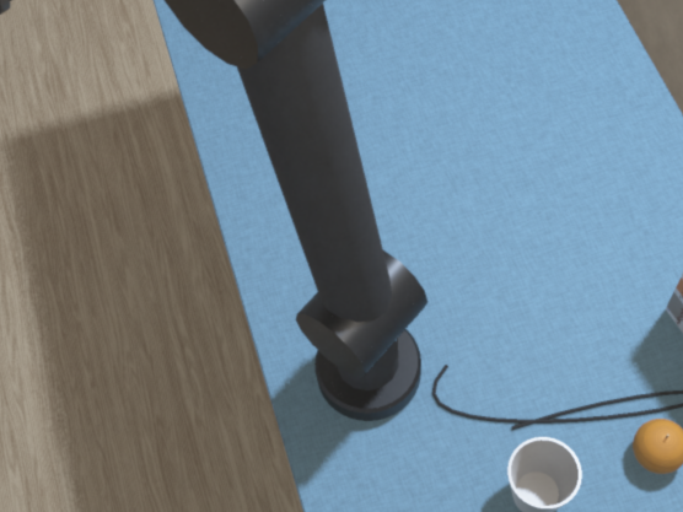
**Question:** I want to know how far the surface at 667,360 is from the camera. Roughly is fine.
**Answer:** 118cm

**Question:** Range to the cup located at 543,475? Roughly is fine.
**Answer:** 112cm

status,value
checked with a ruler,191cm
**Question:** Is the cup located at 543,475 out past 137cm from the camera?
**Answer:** Yes

